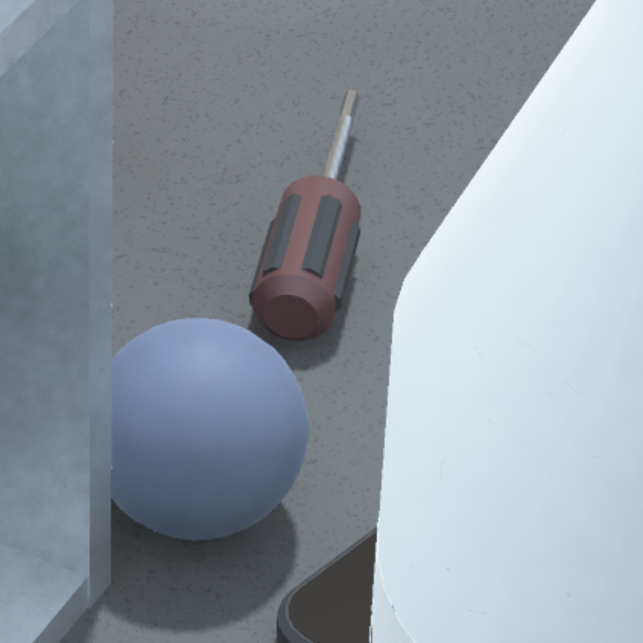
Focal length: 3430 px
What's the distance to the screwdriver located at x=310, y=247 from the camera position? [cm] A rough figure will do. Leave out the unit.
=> 71
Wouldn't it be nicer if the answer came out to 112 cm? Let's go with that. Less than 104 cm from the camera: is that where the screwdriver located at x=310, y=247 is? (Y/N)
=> Y.
